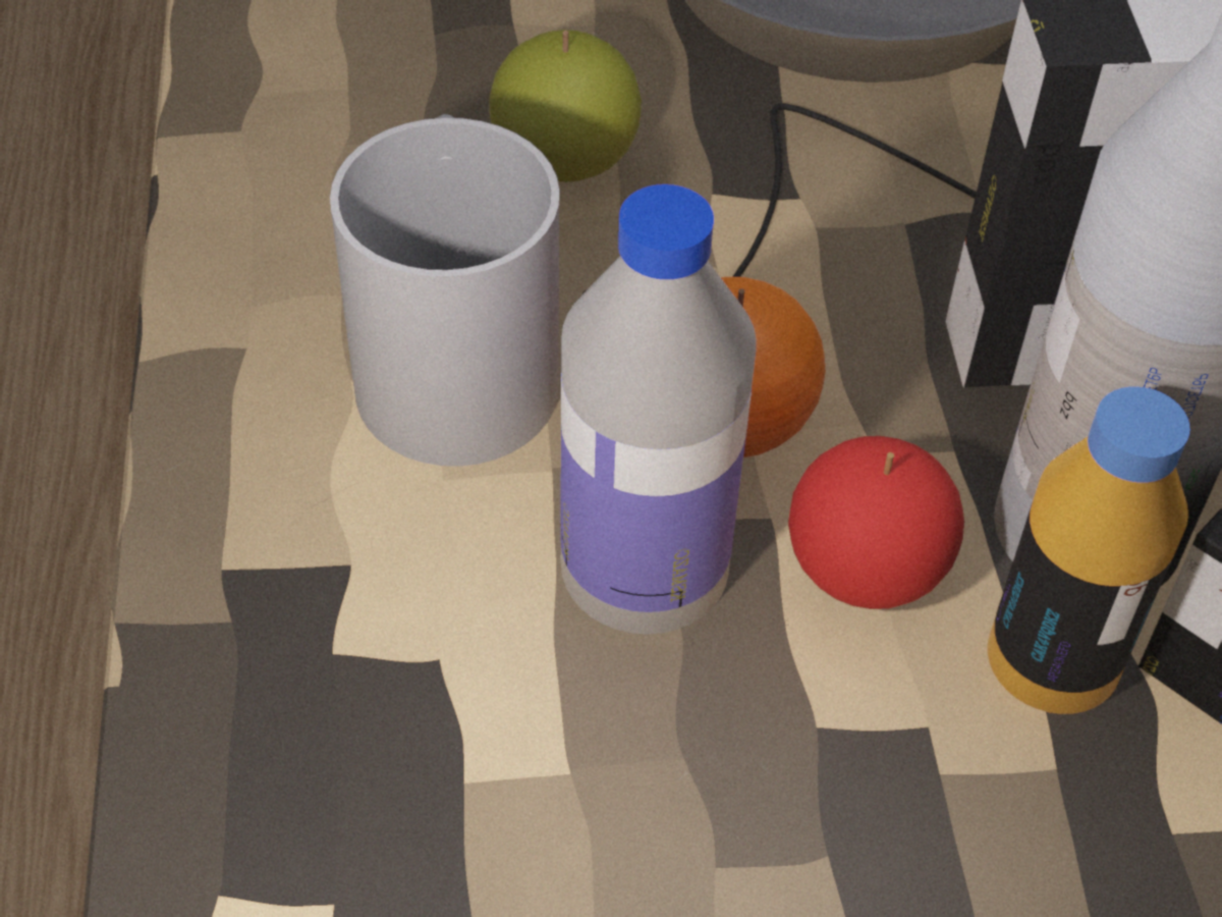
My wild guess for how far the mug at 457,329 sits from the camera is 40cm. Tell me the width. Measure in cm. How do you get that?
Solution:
Distance from the camera ≈ 72.4 cm
Edges: (343, 304), (558, 276)
Size in pixels = sqrt((558 - 343)^2 + (304 - 276)^2) = 217 px
Focal length ≈ 1880 px
Real size = distance from the camera * size in pixels / focal length = 72.4 * 217 / 1880 = 8.4 cm
